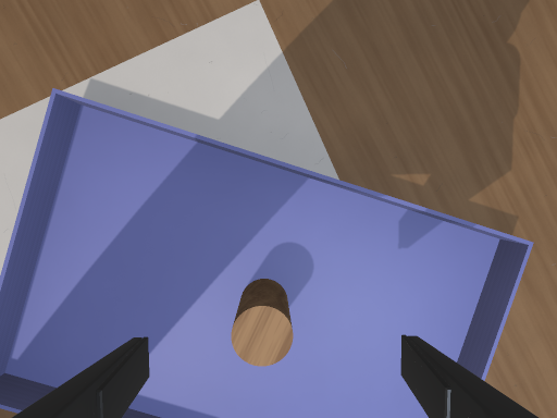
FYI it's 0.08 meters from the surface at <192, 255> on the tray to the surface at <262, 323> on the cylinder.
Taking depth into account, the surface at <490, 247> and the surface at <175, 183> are 0.23 meters apart.
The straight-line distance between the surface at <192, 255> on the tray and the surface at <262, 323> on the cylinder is 0.08 meters.
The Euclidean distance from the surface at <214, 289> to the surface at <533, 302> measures 0.23 meters.
